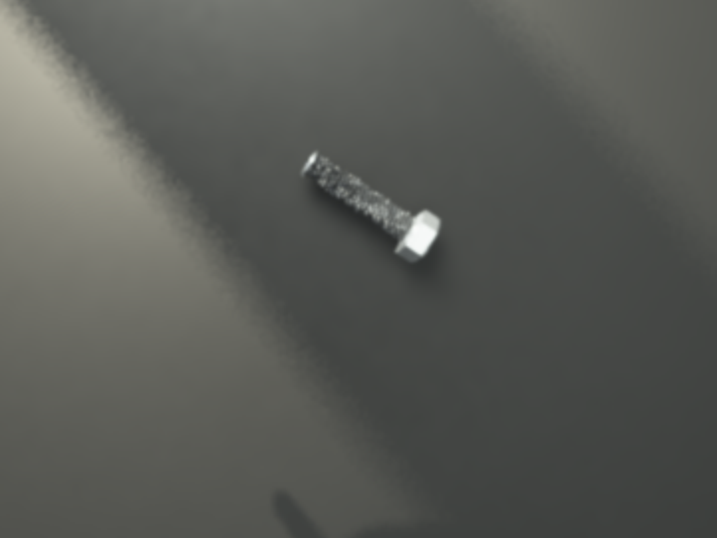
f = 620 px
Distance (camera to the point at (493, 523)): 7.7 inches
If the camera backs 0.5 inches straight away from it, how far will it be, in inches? 8.2 inches
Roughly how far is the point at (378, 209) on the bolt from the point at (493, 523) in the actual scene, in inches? about 4 inches
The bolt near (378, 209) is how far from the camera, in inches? about 6.6 inches
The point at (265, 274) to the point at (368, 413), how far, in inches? about 2 inches
